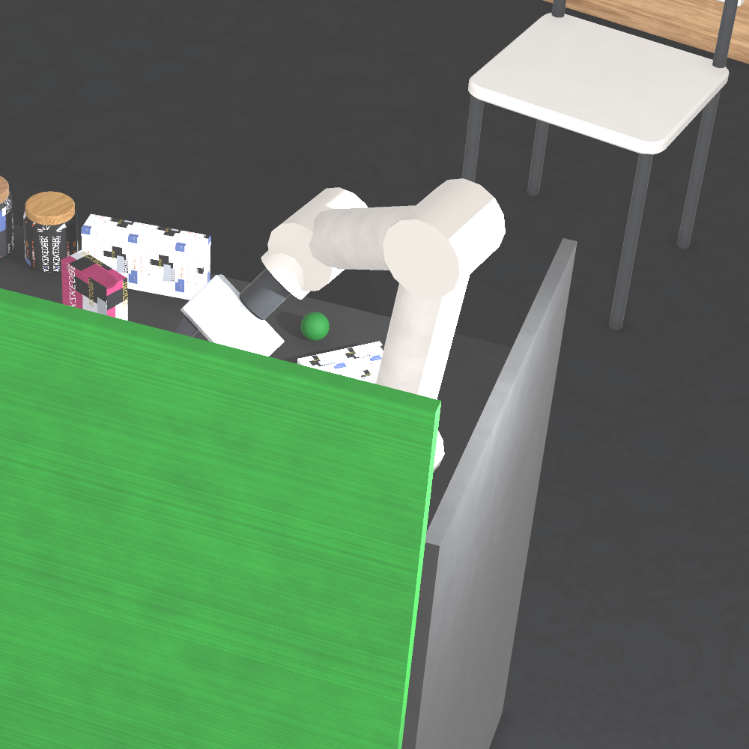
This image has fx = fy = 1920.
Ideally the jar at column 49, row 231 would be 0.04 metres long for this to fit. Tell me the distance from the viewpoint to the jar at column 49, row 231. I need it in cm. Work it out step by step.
Actual size: about 11.6 cm
Endpoints: (49, 191), (52, 272)
Size in pixels = sqrt((52 - 49)^2 + (272 - 191)^2) = 81 px
Distance = focal length * actual size / size in pixels = 1920 * 11.6 / 81 = 275.0 cm
